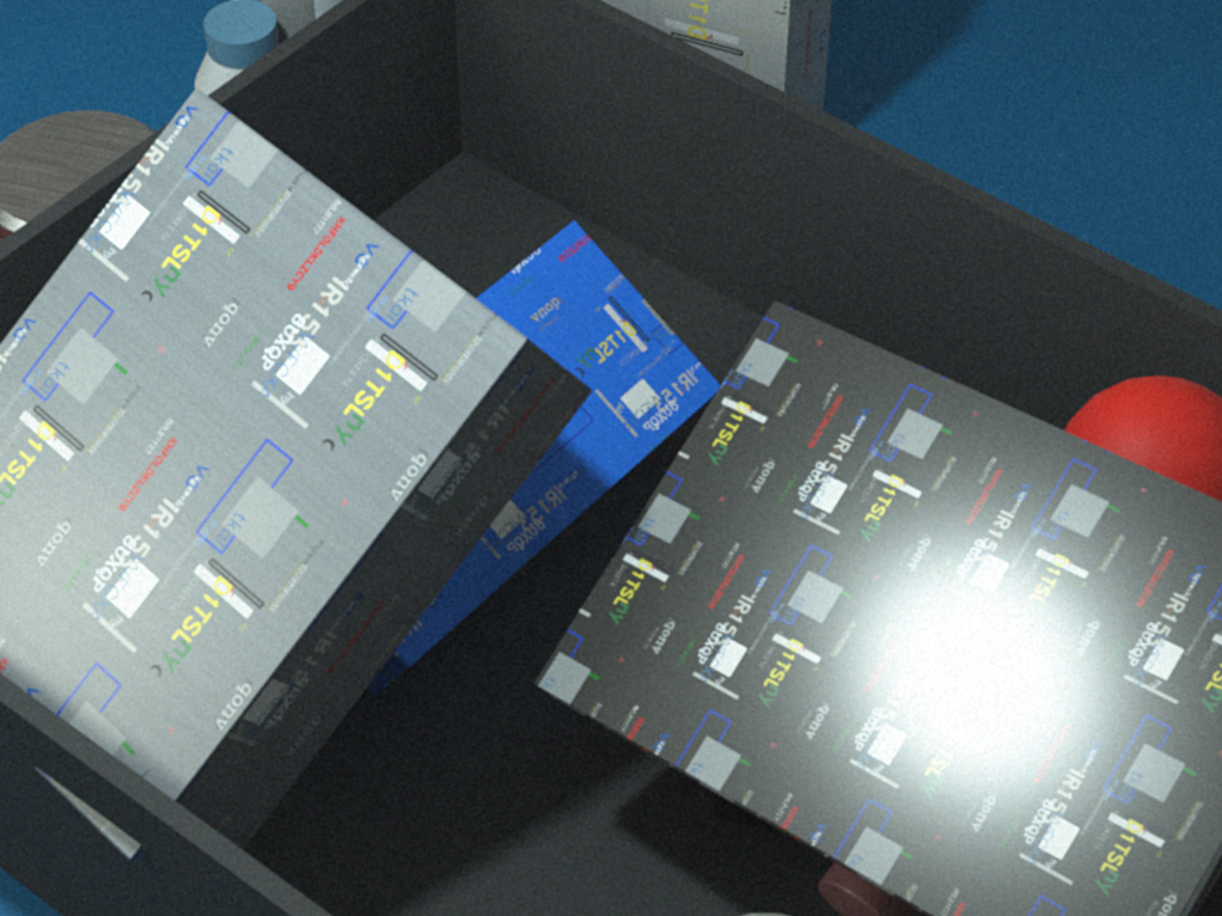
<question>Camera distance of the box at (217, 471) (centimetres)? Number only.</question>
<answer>87.1</answer>
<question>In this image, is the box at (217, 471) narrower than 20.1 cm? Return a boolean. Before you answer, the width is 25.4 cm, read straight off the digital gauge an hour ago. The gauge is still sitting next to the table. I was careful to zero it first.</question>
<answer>False.</answer>
